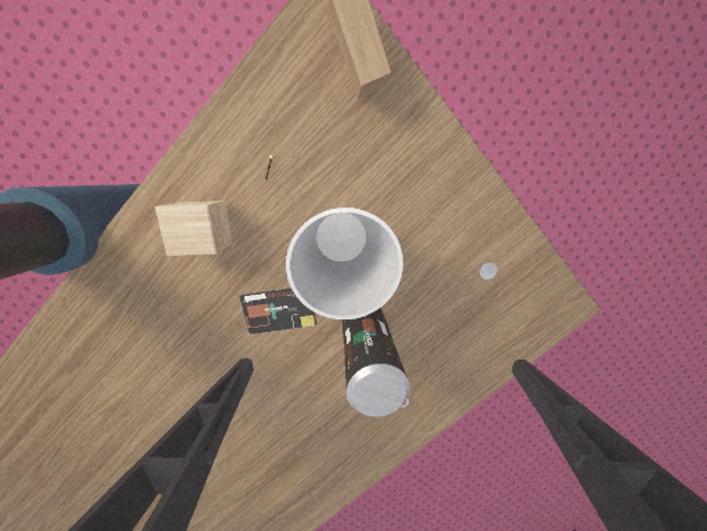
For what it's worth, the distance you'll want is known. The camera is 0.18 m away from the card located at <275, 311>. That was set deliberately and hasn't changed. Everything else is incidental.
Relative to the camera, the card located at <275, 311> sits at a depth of 0.18 m.
